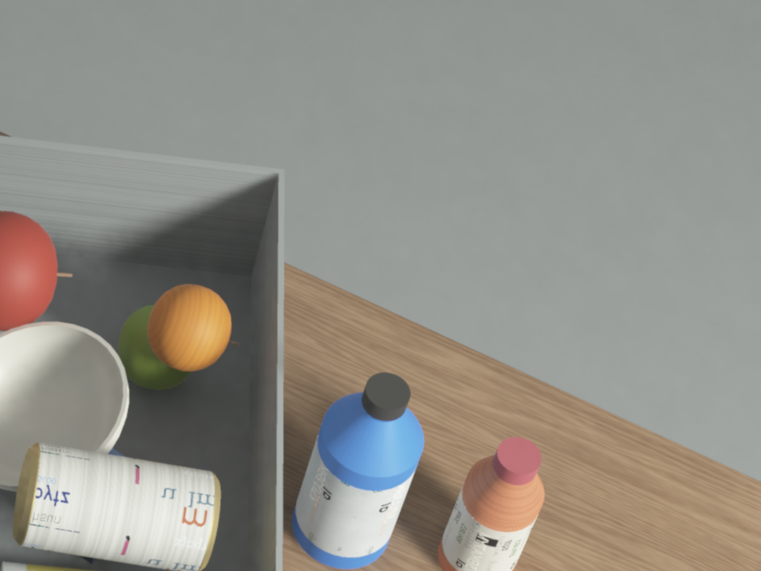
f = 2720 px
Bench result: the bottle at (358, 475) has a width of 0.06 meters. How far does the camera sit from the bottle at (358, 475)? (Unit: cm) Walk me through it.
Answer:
Actual span ≈ 6.0 cm (your figure)
Edge pixels: (312, 453), (409, 485)
Span in pixels = √((409 - 312)² + (485 - 453)²) = 102 px
Distance from the camera = focal length × actual span / span in pixels = 2720 × 6.0 / 102 = 160.0 cm
